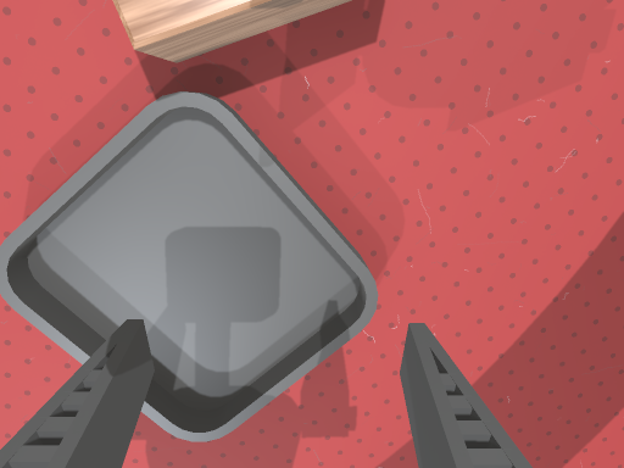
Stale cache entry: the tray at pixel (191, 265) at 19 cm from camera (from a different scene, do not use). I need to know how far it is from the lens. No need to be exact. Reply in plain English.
About 20 cm from the camera.
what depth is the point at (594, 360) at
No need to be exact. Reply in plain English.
The depth is 24 cm.
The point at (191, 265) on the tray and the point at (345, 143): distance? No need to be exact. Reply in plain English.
Approximately 9 cm.
